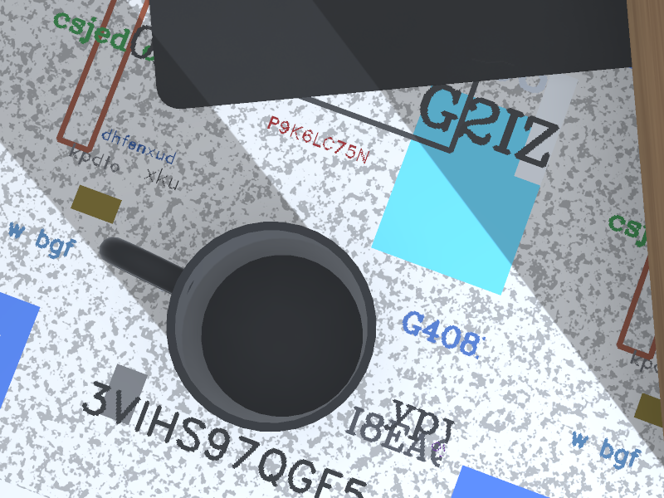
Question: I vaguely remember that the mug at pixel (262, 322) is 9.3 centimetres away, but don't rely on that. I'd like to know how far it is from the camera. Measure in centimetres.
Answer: 54.8 centimeters

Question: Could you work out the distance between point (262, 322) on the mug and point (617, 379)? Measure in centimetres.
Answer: 14.6 centimeters

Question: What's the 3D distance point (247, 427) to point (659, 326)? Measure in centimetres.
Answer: 18.3 centimeters

